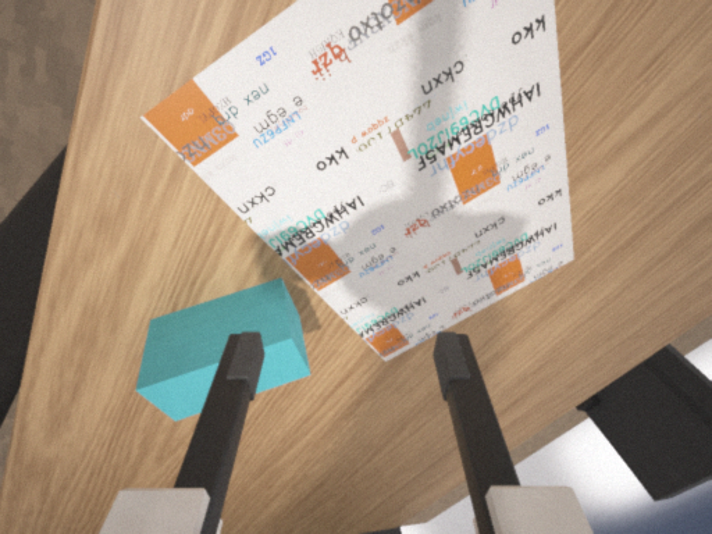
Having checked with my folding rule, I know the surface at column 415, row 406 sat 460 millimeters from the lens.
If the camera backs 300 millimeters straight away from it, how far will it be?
760 millimeters

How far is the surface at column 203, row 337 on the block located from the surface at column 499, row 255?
243 millimeters

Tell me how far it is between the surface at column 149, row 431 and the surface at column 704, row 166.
553 millimeters

